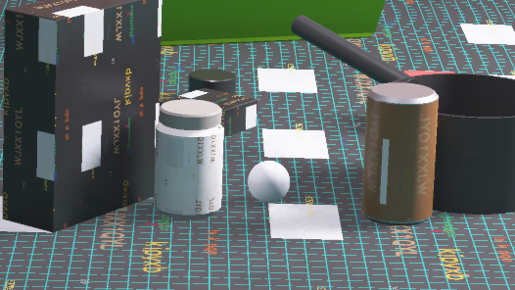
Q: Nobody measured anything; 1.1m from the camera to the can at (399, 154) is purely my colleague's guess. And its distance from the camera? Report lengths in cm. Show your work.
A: Actual size: about 6.5 cm
Edges: (365, 152), (435, 156)
Size in pixels = sqrt((435 - 365)^2 + (156 - 152)^2) = 70 px
Focal length: about 2410 px
Distance from the camera = focal length * actual size / size in pixels = 2410 * 6.5 / 70 = 223.8 cm
